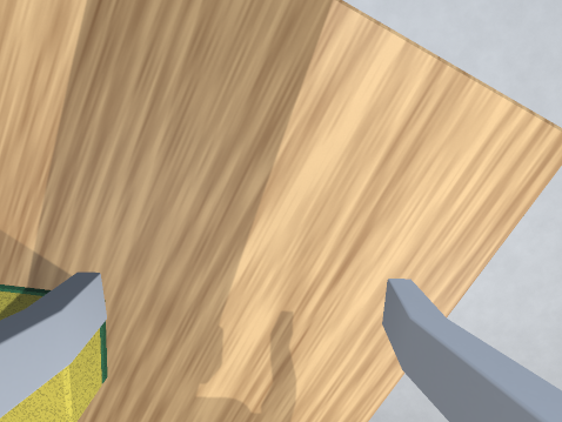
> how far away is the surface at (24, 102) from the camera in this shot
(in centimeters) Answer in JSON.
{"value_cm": 18.3}
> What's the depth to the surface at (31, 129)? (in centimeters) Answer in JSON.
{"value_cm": 18.6}
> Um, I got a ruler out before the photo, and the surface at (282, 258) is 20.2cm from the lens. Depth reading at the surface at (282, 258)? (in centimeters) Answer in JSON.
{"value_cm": 20.2}
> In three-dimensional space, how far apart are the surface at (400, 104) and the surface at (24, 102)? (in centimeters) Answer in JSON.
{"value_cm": 18.9}
